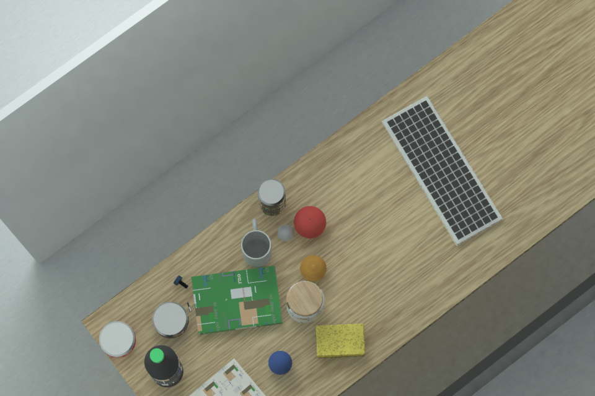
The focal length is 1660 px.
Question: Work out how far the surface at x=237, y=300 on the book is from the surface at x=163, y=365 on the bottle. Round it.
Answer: 0.3 m

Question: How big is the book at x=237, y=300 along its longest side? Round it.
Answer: 0.2 m

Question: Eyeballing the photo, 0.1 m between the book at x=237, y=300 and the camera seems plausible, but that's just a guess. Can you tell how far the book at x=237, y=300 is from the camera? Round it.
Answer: 4 m

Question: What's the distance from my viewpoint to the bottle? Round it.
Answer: 3.7 m

